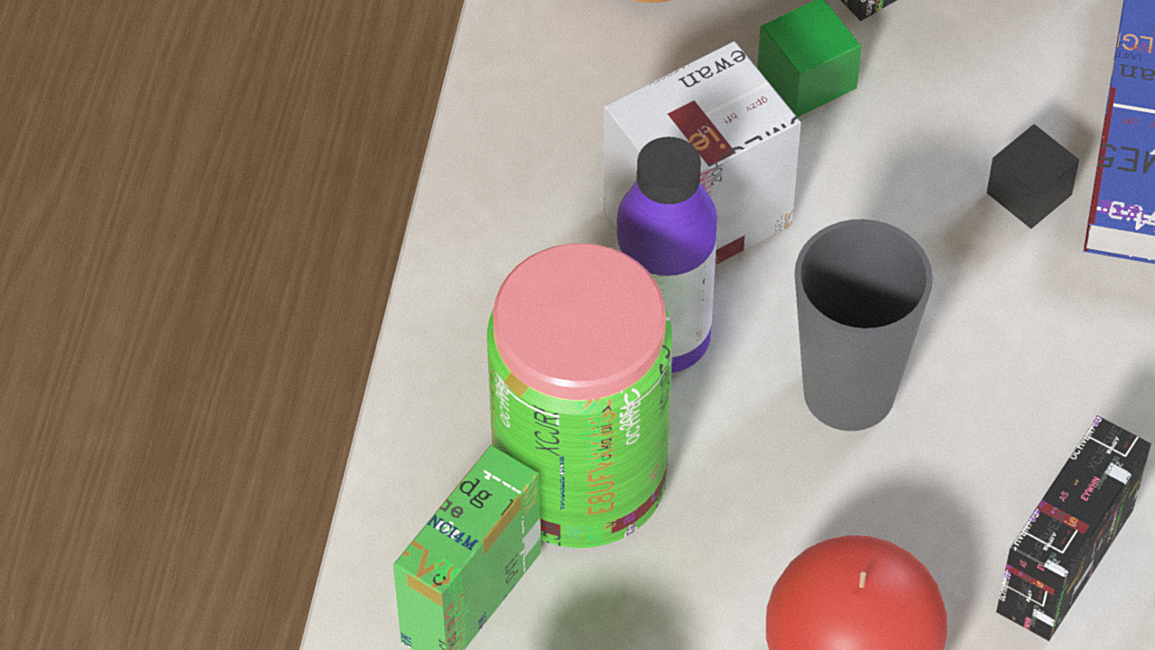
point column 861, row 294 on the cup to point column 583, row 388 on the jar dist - 0.2 meters.
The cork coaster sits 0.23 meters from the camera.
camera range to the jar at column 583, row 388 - 1.5 meters.
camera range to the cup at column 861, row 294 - 1.64 meters.
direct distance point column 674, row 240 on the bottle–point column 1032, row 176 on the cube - 0.22 meters.
